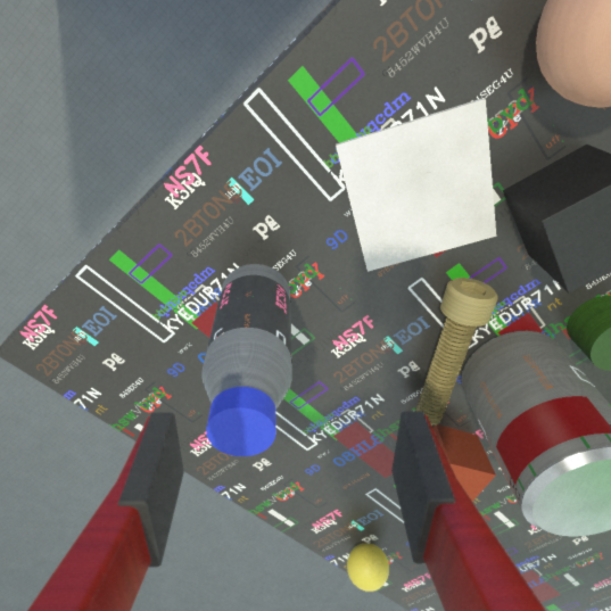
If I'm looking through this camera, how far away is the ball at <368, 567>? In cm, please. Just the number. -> 42.2
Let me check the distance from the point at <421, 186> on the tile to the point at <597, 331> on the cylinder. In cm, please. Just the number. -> 15
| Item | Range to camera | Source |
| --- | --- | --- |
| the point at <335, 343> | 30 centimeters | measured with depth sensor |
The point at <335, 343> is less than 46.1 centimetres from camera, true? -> Yes.
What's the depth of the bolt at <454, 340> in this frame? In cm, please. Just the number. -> 27.5
